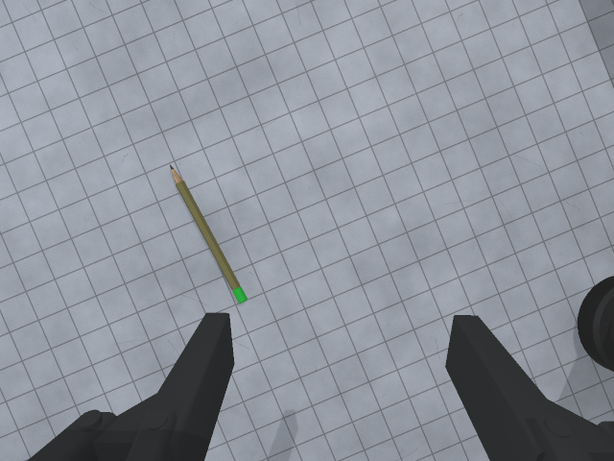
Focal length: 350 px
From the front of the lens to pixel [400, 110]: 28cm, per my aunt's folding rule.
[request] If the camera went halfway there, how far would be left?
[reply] 14cm
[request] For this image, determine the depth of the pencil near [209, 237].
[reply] 27.3cm
